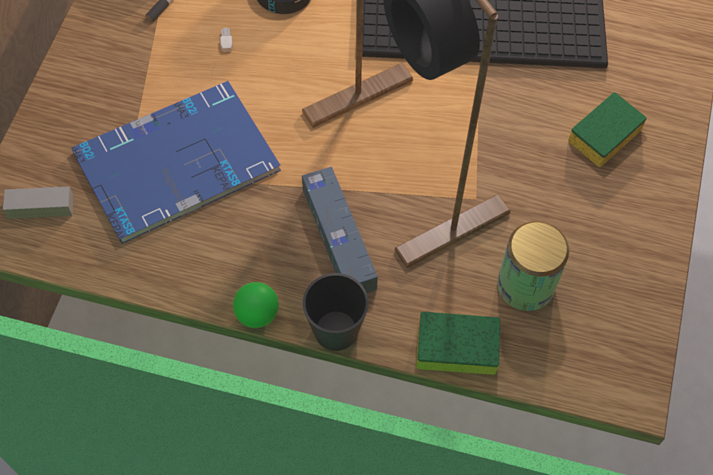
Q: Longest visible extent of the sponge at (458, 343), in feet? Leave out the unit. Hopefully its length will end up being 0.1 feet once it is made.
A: 0.3
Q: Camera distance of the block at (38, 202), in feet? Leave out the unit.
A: 4.5
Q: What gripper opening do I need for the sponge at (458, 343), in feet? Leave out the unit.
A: 0.2
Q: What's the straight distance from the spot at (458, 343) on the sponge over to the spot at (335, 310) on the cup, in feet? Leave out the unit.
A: 0.5
